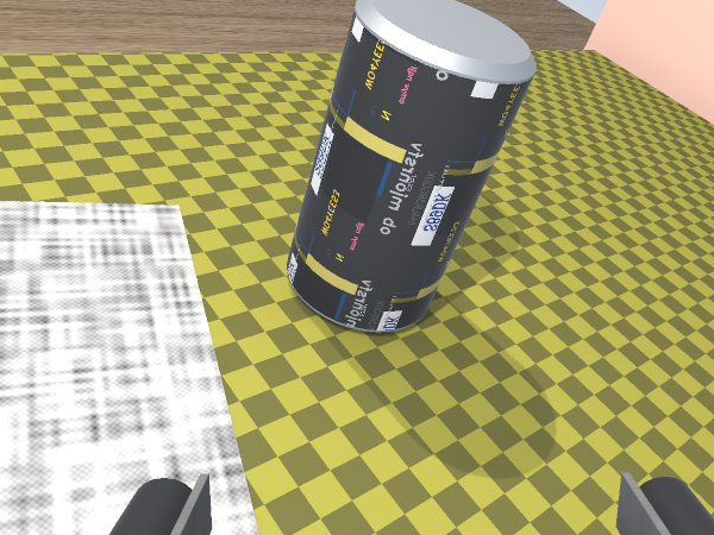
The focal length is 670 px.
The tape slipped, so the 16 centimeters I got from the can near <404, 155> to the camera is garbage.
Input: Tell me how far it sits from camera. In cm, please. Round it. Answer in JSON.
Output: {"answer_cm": 22}
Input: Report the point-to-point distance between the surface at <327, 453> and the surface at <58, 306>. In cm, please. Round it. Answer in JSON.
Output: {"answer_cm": 11}
